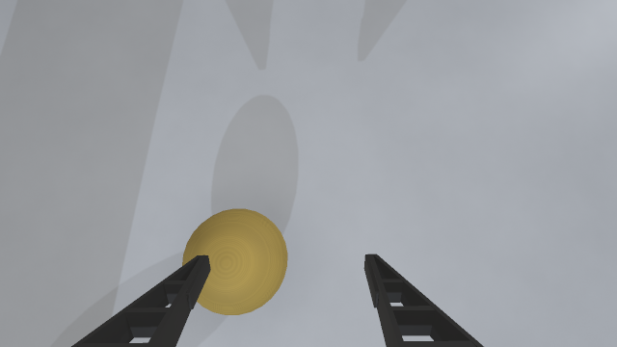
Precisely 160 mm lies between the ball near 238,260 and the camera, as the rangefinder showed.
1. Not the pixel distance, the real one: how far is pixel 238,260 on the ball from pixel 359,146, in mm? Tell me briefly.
Straight line: 142 mm.
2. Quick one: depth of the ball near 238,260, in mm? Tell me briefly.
According to the information above, 160 mm.
